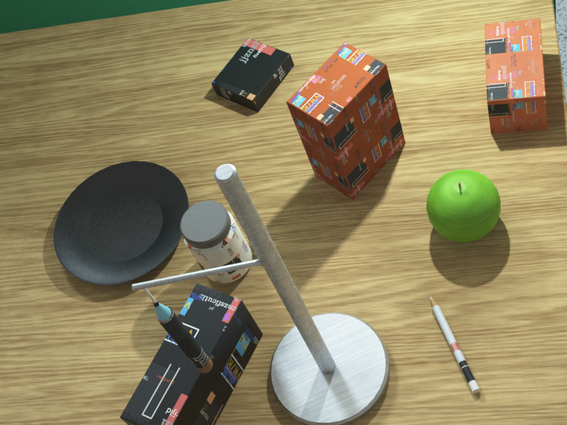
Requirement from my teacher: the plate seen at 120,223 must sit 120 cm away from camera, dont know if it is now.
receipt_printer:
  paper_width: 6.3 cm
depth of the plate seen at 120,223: 129 cm
